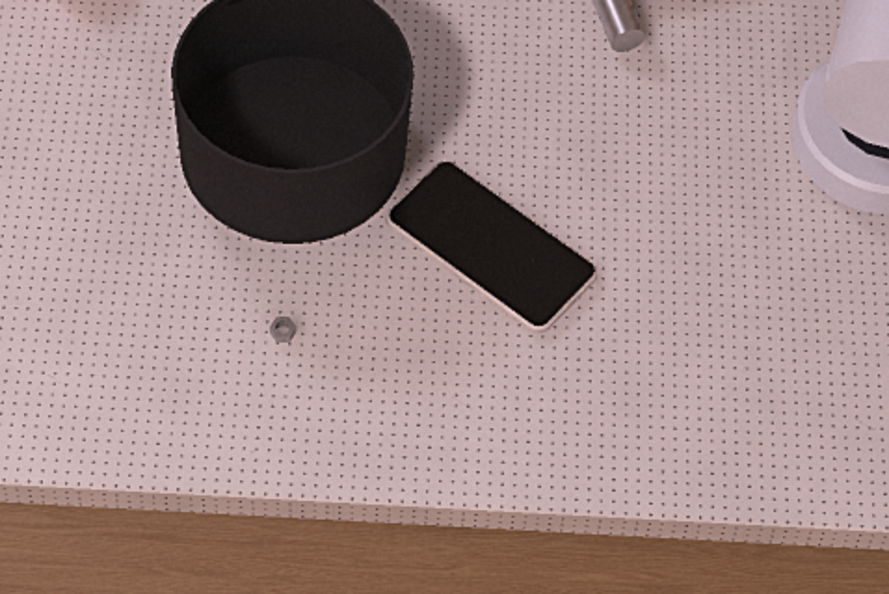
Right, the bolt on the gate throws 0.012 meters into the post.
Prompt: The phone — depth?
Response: About 2.07 meters.

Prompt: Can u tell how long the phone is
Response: About 0.15 meters.

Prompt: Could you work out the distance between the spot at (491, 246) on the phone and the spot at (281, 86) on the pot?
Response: About 0.21 meters.

